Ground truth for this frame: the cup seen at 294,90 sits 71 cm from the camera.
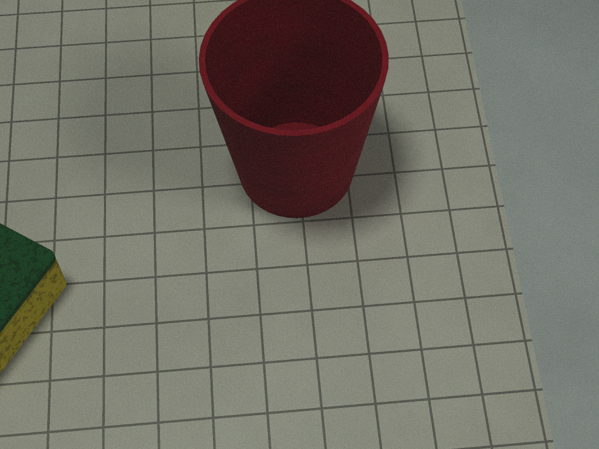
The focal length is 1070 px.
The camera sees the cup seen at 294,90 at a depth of 71 cm.
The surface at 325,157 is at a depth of 62.5 cm.
